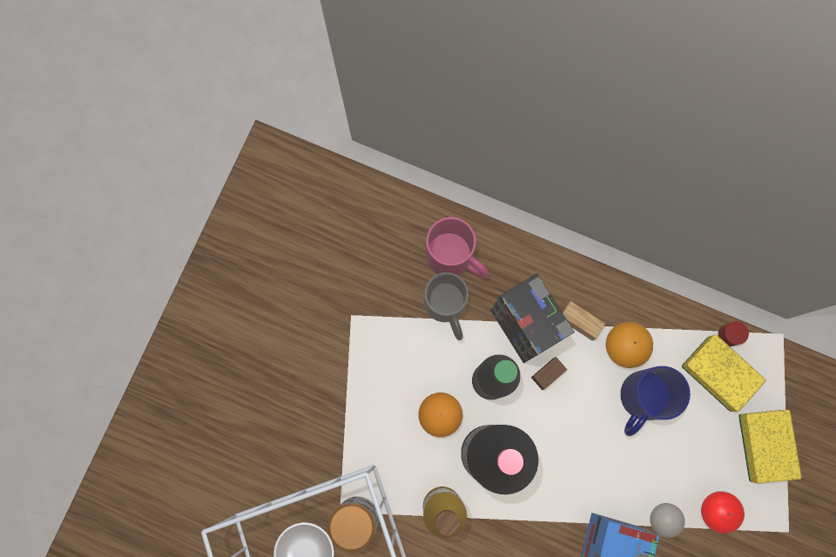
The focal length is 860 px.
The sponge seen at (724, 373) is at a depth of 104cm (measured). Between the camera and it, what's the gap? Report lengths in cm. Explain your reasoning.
Distance from the camera = 104.0 cm (given)
So the depth is 104.0 cm.
